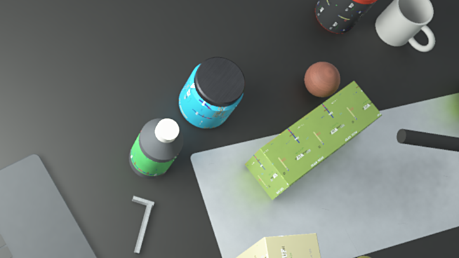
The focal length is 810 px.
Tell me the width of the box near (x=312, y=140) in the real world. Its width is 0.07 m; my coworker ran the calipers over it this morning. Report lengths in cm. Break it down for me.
True size ~ 7.0 cm (given)
Answer: 7.0 cm
